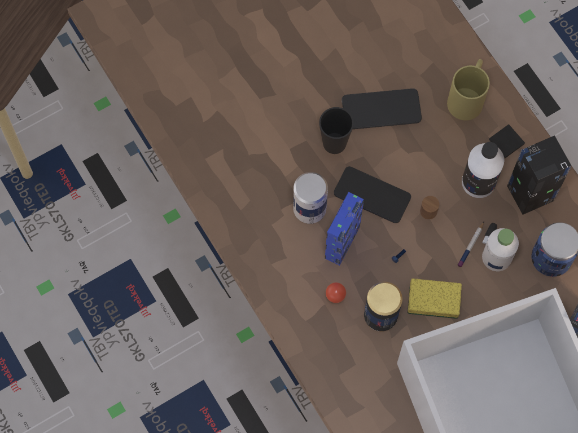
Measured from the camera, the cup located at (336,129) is 3 metres away.
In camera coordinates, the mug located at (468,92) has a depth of 3.1 metres.
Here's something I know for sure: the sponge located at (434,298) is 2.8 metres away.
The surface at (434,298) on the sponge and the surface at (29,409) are 1.2 metres apart.
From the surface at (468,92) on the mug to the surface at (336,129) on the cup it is 0.3 metres.
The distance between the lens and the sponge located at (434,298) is 2.8 metres.
